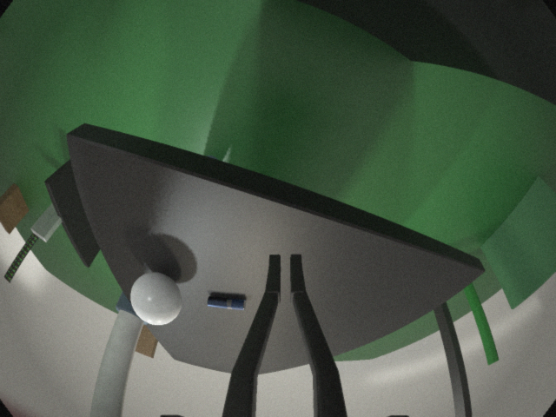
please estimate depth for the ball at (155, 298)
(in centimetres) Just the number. 18.7
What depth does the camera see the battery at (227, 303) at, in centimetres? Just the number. 24.6
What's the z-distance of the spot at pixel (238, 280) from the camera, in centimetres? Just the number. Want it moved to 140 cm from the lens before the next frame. 22.3
